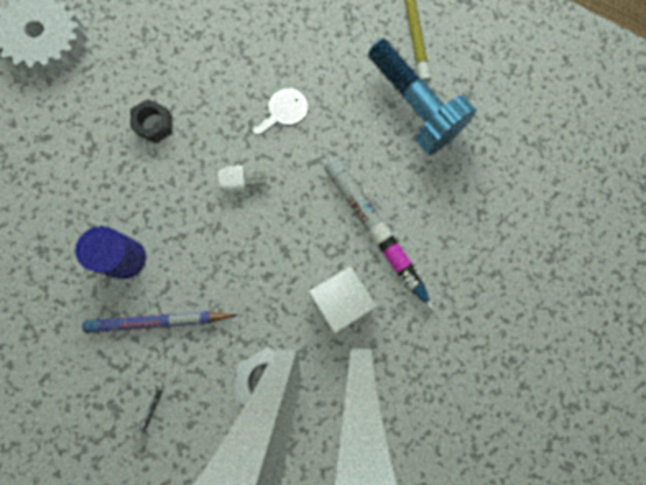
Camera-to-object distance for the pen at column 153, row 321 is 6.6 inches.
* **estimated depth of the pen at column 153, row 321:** 6.6 inches
